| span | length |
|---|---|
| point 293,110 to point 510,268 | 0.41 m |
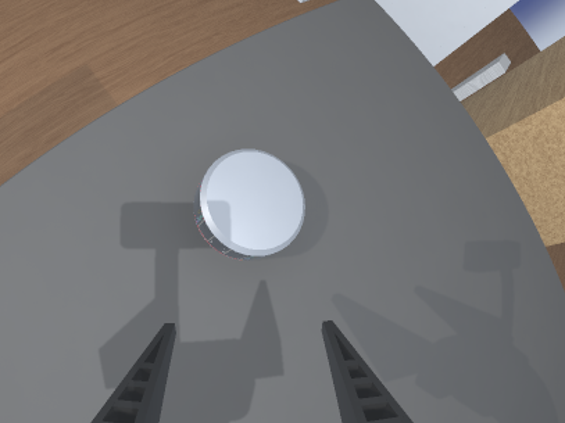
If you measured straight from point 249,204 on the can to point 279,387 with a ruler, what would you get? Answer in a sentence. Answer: I get 0.169 m.
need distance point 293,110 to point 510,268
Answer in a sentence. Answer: You said it's 0.41 m.
